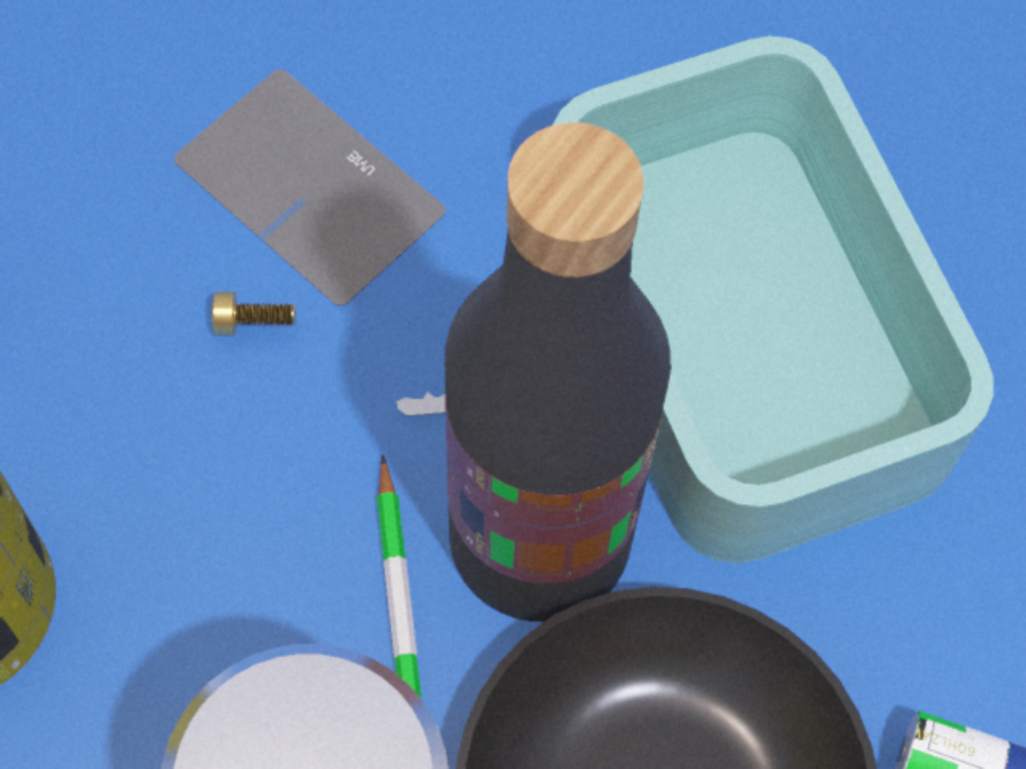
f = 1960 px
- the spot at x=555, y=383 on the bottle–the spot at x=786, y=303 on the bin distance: 8.3 inches
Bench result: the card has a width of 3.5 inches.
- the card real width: 3.5 inches
